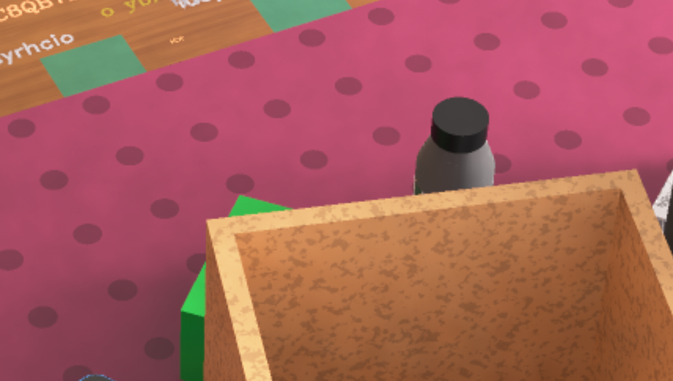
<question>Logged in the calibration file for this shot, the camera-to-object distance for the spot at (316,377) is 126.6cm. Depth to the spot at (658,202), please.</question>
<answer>Relative to the camera, the spot at (658,202) sits at a depth of 137.9cm.</answer>
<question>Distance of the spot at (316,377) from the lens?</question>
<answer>The spot at (316,377) has a depth from the camera of 126.6cm.</answer>
